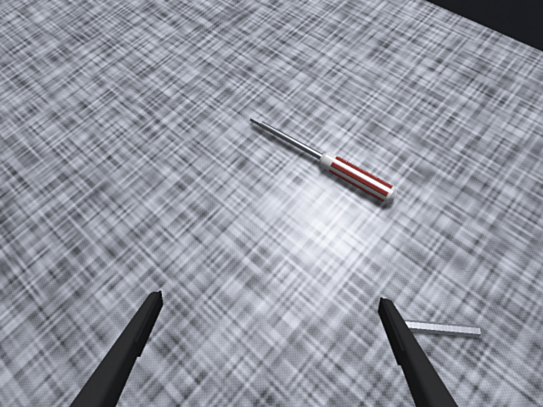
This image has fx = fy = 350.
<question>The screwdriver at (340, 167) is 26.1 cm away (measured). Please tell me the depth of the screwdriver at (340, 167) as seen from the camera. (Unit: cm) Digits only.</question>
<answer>26.1</answer>
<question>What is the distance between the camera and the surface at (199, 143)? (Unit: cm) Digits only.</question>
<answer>29.4</answer>
